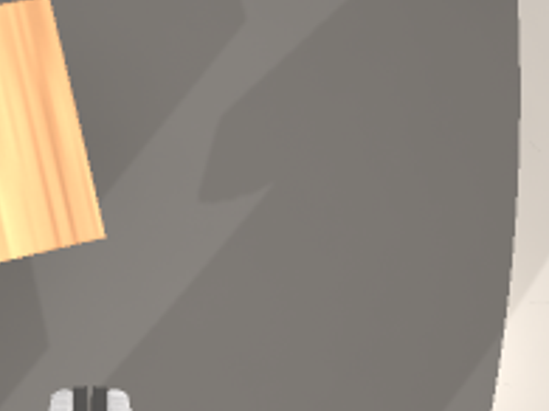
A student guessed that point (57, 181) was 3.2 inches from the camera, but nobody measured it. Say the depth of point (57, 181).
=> The depth is 4 inches.
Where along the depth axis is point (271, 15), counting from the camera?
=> Somewhere near 6.4 inches.
